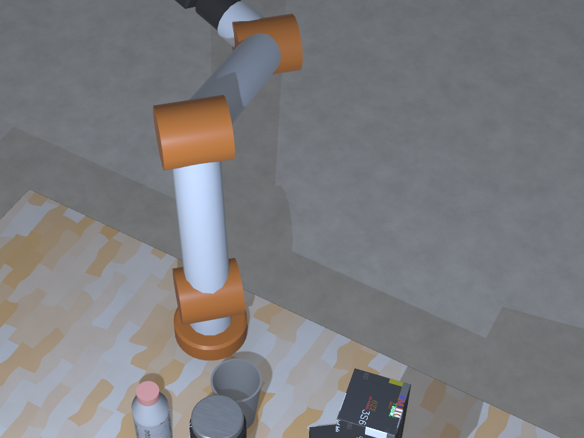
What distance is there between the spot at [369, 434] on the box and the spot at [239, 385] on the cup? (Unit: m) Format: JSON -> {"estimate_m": 0.34}
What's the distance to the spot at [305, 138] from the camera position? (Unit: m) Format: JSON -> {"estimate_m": 2.83}
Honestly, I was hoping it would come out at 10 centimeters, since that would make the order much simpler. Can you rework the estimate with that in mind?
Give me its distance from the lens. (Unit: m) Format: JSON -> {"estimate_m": 2.83}
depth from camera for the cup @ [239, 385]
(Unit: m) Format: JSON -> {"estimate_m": 1.59}
